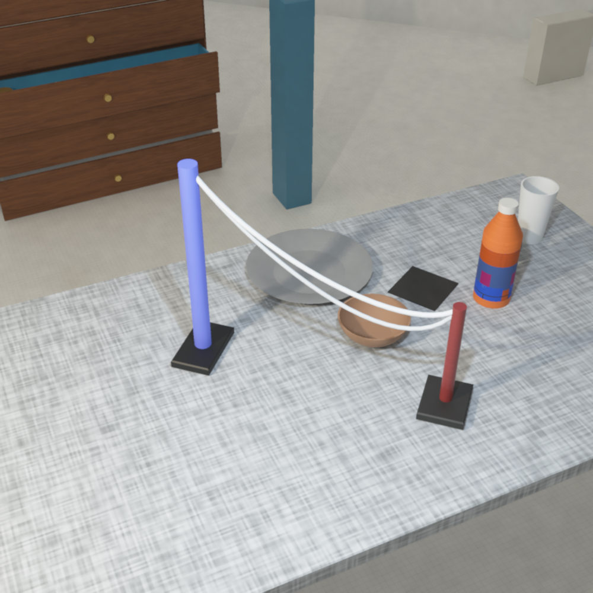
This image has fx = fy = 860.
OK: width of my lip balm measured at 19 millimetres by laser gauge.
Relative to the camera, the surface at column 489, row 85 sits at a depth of 4064 millimetres.
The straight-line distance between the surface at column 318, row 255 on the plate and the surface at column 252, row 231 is 389 millimetres.
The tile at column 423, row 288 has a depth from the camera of 1488 millimetres.
